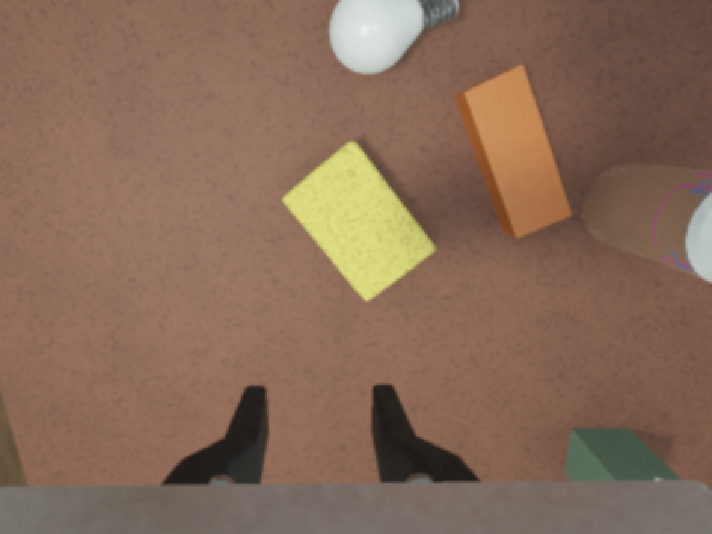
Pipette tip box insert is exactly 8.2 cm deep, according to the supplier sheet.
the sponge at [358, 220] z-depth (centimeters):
37
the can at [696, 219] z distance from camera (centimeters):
29
